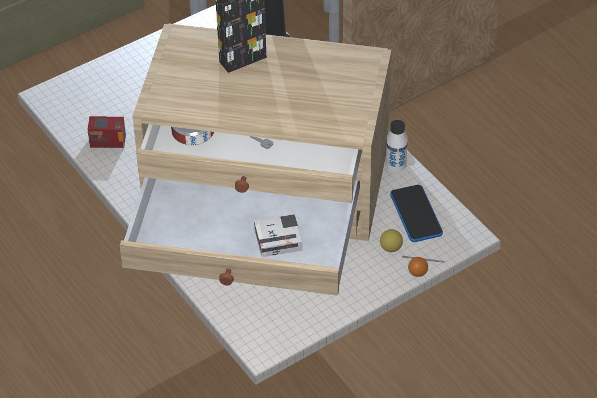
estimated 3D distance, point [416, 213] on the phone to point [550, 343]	3.3 ft
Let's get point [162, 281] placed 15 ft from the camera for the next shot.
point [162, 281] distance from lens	15.2 ft
